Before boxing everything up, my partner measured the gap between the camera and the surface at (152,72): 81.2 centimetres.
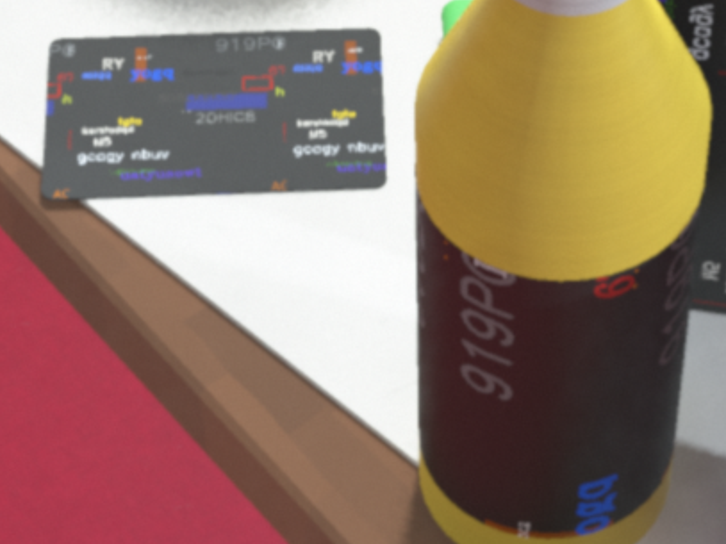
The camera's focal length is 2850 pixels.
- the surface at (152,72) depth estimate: 81.2 centimetres
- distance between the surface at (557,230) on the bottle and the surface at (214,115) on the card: 22.1 centimetres
